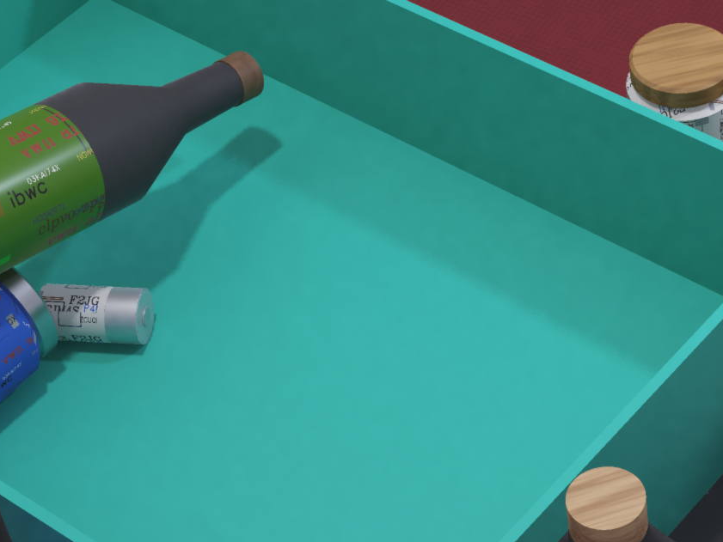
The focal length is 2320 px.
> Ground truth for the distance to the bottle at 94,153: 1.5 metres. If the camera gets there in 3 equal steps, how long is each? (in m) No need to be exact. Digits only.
0.5
